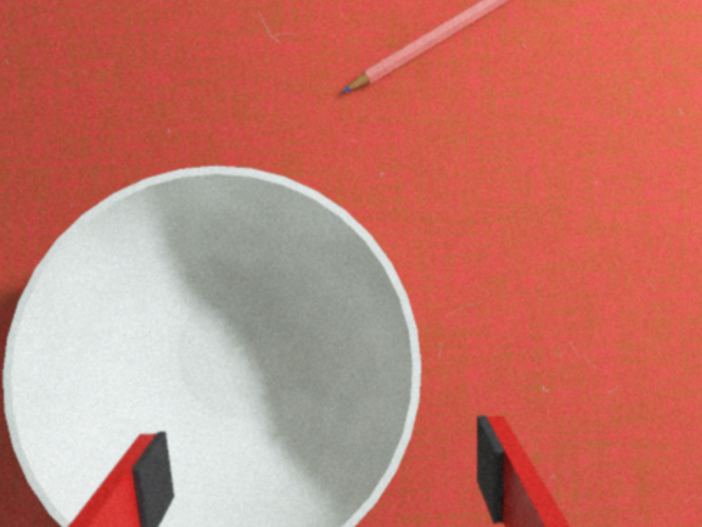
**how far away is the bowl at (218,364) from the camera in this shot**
Approx. 238mm.

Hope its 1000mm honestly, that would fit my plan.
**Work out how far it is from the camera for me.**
Approx. 238mm.

